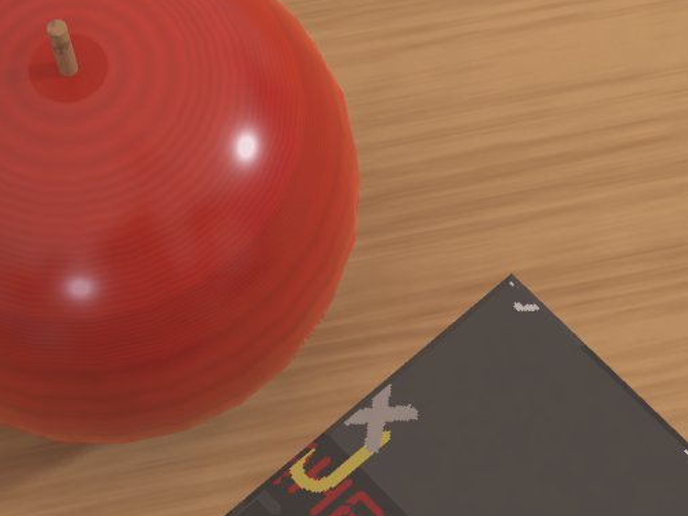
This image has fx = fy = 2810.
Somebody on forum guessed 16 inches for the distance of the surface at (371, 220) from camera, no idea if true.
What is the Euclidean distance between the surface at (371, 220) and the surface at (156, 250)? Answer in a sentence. Measured point to point, the surface at (371, 220) and the surface at (156, 250) are 2.8 inches apart.
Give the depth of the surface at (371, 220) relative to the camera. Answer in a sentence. The z-distance from the camera to the surface at (371, 220) is 16.9 inches.
